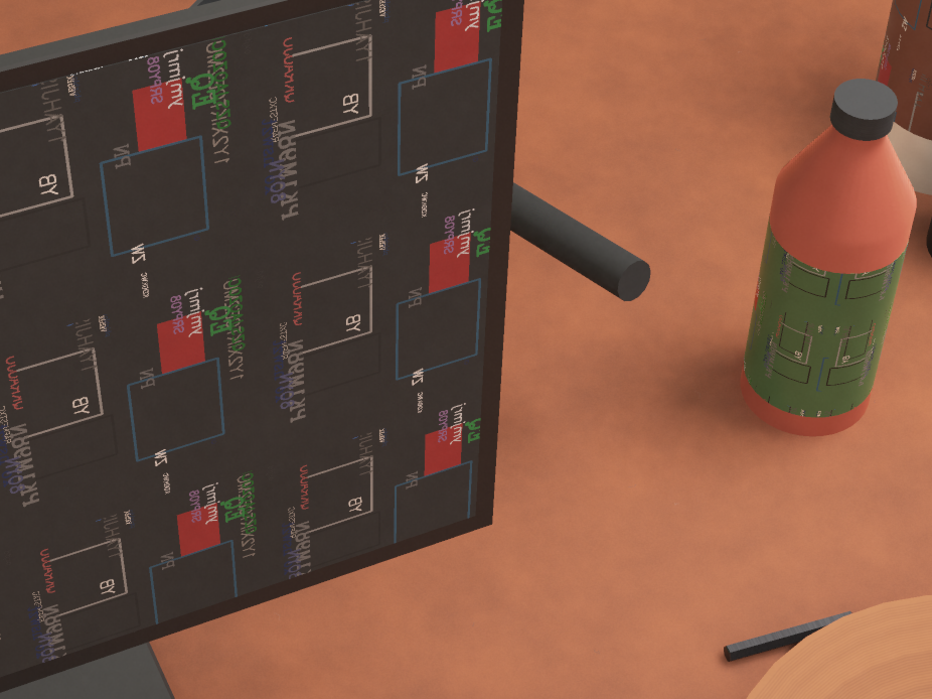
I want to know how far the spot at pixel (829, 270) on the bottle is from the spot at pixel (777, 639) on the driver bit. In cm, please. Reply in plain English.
My estimate is 18.1 cm.

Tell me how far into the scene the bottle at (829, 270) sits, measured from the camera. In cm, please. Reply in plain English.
Roughly 108.3 cm.

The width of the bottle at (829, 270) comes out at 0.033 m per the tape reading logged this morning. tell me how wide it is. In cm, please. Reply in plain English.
That's given as 3.3 cm.

